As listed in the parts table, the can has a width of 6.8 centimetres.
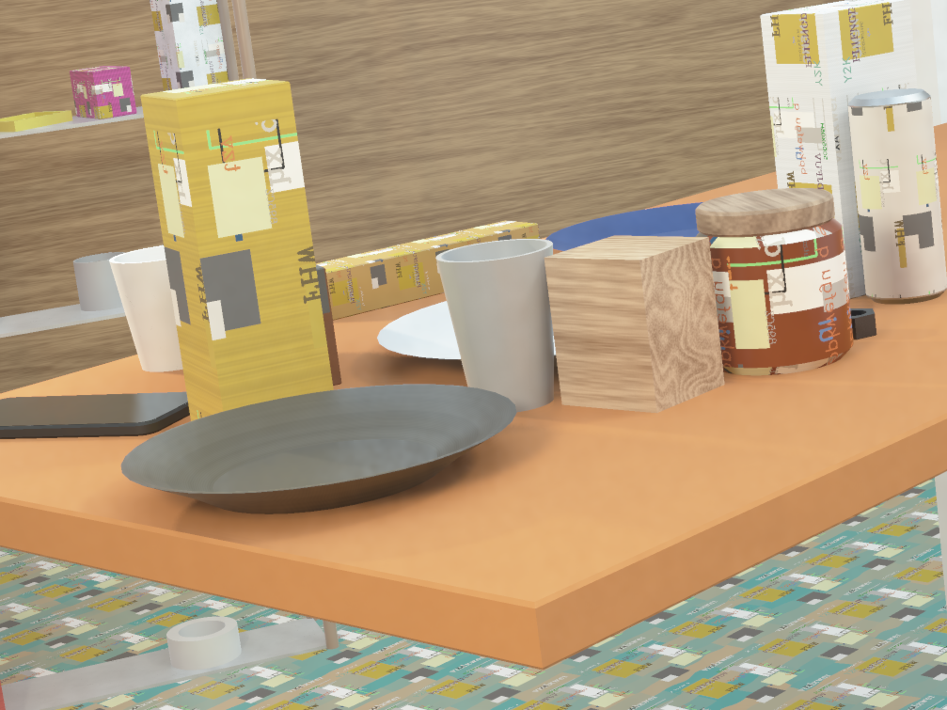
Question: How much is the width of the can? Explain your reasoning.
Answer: Physical span ≈ 6.8 cm, as given
There's nothing to calculate: the width is 6.8 cm.
